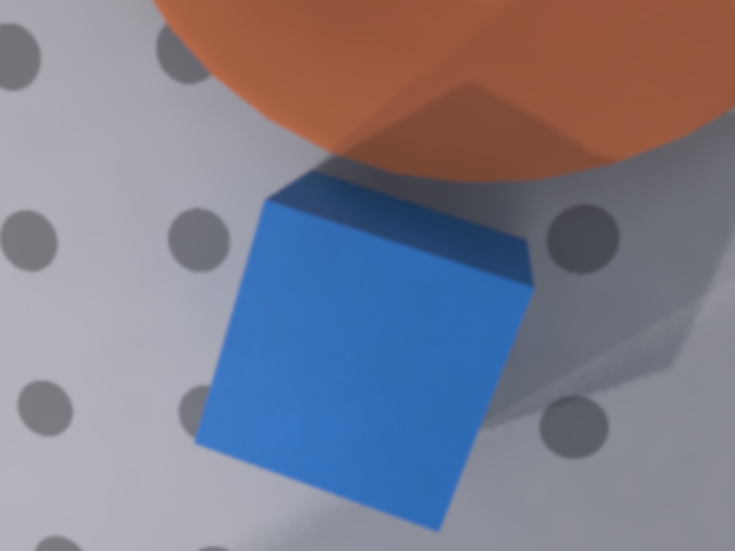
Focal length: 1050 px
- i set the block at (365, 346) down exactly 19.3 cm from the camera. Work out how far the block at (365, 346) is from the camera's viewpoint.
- Using the given value, 19.3 cm.
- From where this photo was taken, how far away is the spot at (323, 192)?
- It's 21.5 cm away.
